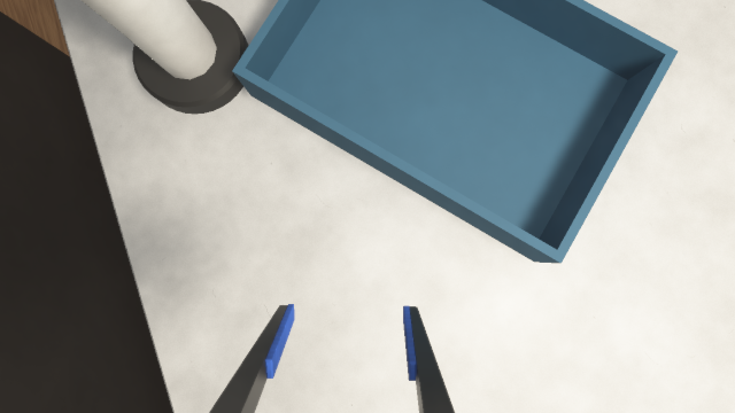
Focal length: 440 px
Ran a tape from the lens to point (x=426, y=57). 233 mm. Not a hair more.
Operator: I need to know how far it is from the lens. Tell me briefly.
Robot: 233 mm.
